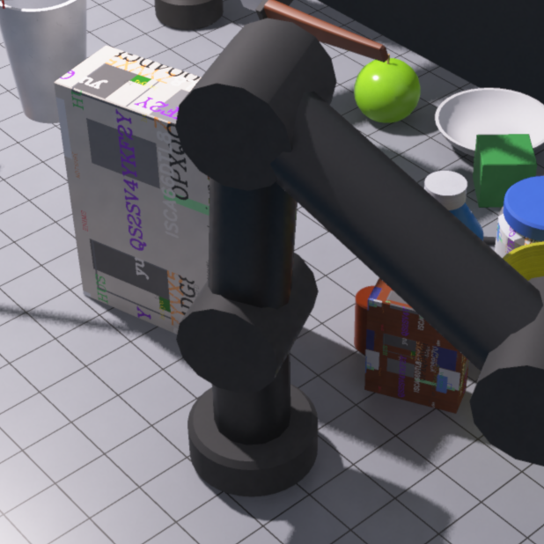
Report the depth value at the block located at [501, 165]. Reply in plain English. Close to 115.4 centimeters.
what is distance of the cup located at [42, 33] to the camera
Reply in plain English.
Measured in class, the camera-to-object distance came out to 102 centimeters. Depth: 102 centimeters.
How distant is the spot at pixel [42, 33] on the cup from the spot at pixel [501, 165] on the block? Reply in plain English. 41 centimeters
